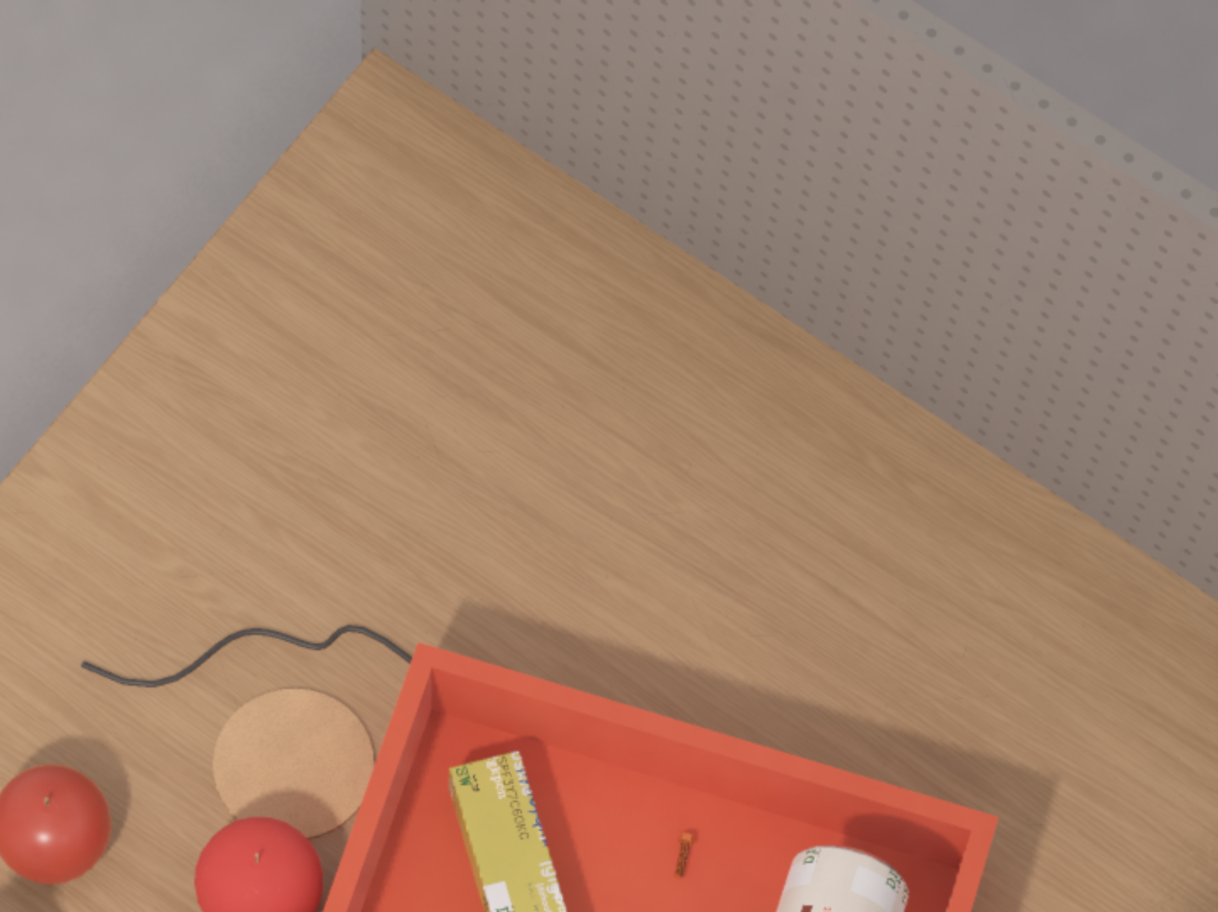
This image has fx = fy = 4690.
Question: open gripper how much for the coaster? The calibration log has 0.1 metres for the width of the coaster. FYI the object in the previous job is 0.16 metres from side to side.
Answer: 0.1 metres

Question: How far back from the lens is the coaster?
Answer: 3 metres from the camera.

